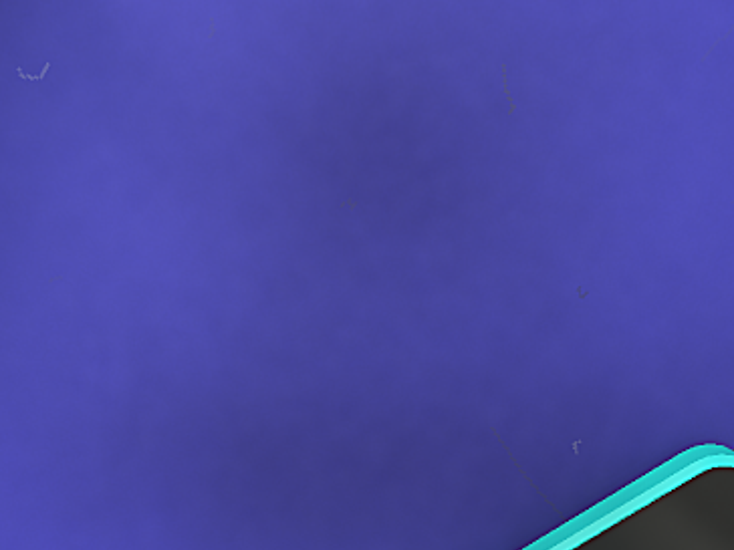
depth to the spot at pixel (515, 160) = 5.4 inches
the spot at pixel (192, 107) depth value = 5.2 inches
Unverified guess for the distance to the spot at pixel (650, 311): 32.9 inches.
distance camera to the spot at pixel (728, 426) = 6 inches
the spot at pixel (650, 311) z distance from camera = 5.7 inches
